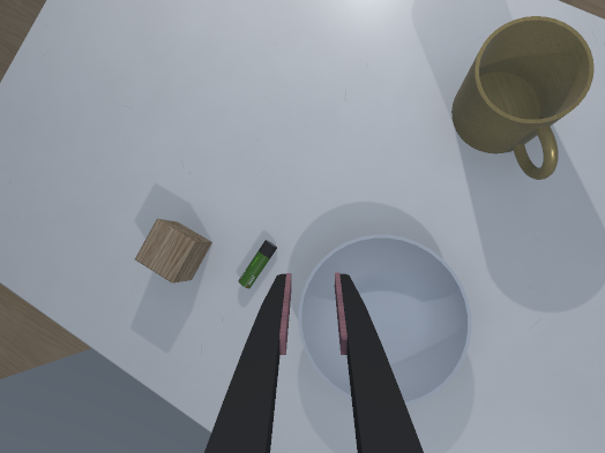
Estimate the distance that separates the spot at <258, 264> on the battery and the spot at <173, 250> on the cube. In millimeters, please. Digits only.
80
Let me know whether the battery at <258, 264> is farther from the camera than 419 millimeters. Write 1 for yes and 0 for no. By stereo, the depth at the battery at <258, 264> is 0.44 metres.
1
